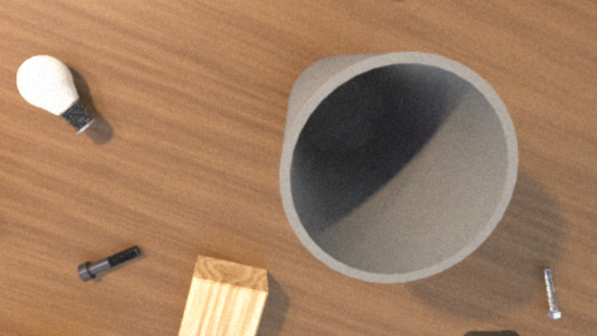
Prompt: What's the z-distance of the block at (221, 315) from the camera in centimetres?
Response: I'd estimate 25.9 cm.

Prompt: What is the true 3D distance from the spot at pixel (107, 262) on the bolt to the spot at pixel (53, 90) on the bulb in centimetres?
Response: It's about 9 cm.

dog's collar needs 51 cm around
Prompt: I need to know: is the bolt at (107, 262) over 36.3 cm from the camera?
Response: no

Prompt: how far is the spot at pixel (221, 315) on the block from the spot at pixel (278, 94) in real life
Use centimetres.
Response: approx 11 cm

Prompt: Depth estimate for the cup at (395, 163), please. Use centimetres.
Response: Roughly 23 cm from the viewpoint.

